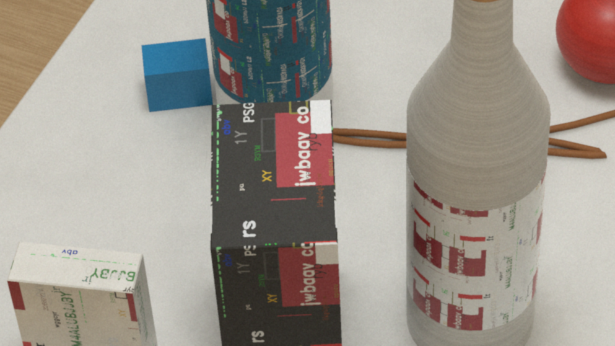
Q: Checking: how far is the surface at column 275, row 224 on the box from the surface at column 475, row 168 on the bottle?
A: approx 10.9 centimeters
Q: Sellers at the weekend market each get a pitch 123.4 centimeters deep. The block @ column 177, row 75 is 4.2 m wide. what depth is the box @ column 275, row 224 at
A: 104.6 centimeters.
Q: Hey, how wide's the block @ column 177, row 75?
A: 4.2 m can't be right. It looks like about 4.2 centimeters.
